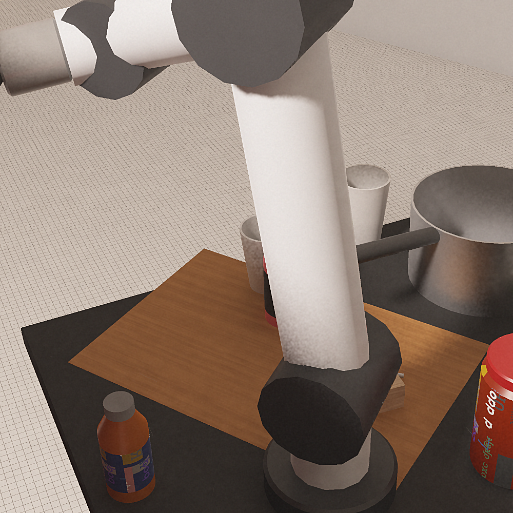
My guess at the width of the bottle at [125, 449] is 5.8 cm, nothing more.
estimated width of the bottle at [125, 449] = 5 cm
